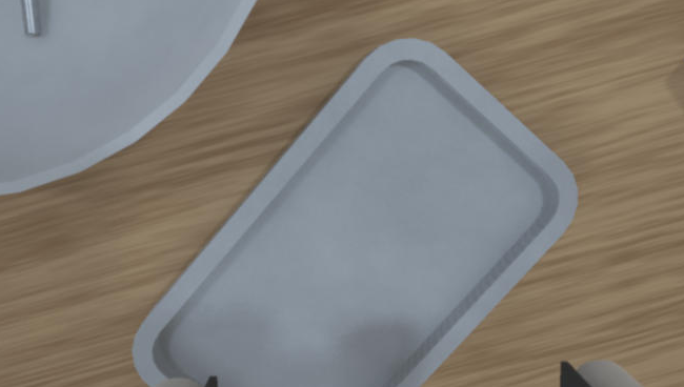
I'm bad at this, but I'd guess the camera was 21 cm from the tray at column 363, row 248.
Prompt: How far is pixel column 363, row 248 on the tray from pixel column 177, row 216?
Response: The vector from pixel column 363, row 248 on the tray to pixel column 177, row 216 has a length of 7.1 cm.

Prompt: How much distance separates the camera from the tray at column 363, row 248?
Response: The camera is separated from the tray at column 363, row 248 by 21.5 cm.

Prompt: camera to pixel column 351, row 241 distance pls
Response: Pixel column 351, row 241 is at a depth of 21.4 cm.

